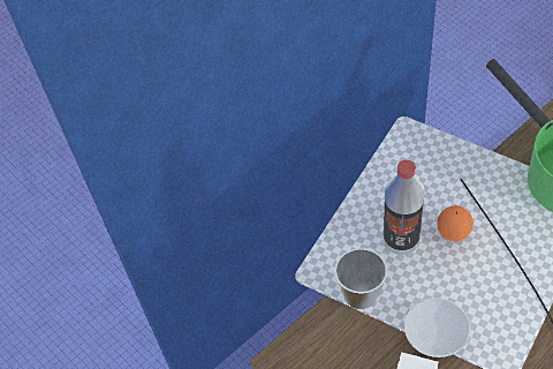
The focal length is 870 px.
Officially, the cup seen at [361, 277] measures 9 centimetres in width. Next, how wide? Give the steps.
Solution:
Physical size ≈ 9.0 cm (your figure)
There's nothing to calculate: the width is 9.0 cm.
